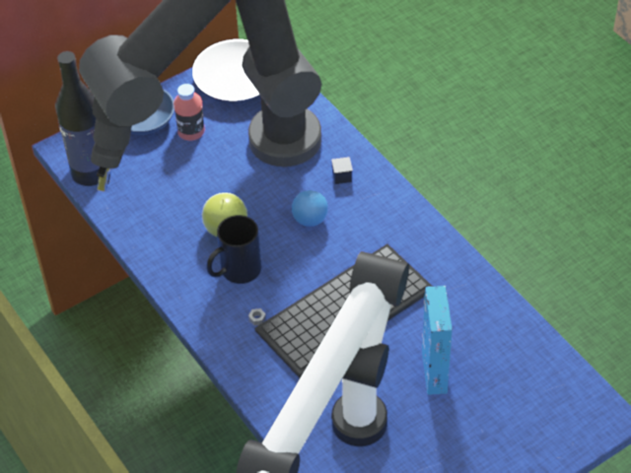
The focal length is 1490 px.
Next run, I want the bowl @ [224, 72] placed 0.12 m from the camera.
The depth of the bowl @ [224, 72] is 3 m.
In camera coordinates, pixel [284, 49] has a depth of 2.64 m.
